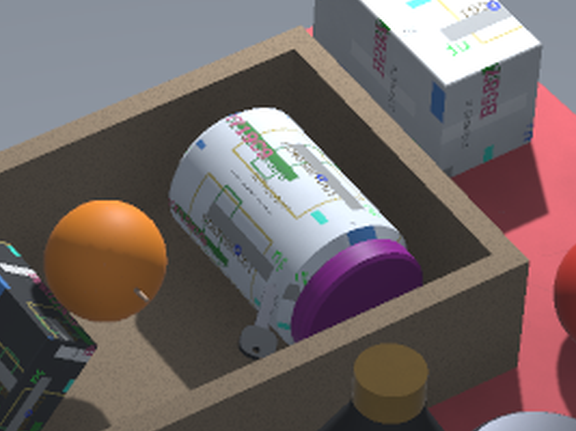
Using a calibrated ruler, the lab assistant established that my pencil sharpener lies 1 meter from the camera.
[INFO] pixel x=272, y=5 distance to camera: 3.83 meters
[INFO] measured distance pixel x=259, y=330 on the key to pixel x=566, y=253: 0.2 meters
